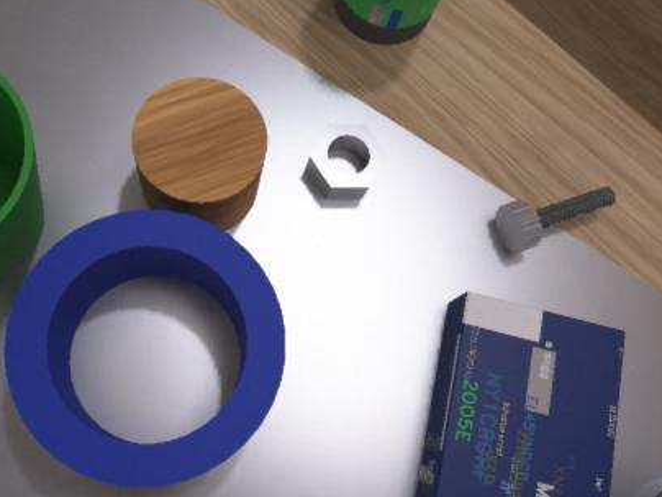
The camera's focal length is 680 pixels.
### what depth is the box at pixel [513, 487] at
284 millimeters

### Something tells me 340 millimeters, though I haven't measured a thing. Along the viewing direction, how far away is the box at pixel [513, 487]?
284 millimeters

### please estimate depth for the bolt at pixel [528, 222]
323 millimeters

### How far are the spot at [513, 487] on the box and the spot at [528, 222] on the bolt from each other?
118 millimeters

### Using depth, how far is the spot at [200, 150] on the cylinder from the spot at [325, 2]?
135 millimeters

